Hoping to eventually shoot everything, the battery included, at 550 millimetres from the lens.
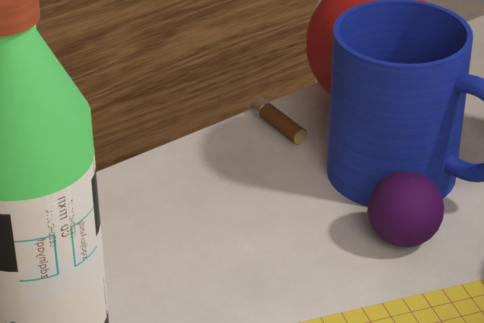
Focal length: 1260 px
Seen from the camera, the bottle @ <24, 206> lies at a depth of 503 millimetres.
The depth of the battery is 747 millimetres.
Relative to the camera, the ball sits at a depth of 638 millimetres.
